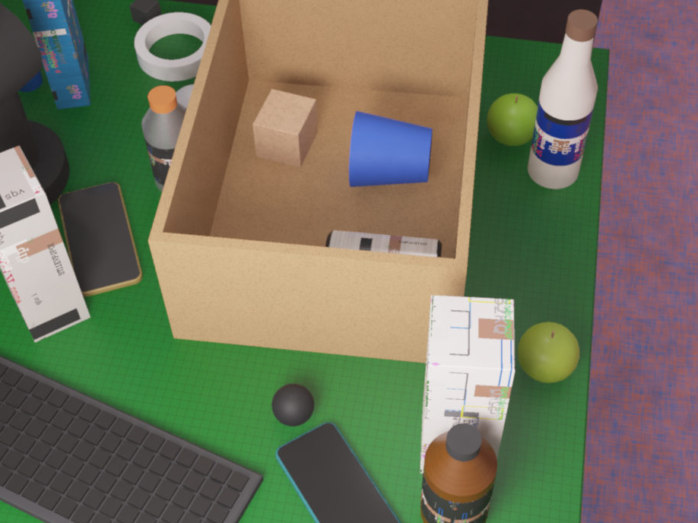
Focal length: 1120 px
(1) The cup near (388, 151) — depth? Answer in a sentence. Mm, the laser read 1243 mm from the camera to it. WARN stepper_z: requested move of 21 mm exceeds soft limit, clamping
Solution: The camera is 1243 mm from the cup near (388, 151).
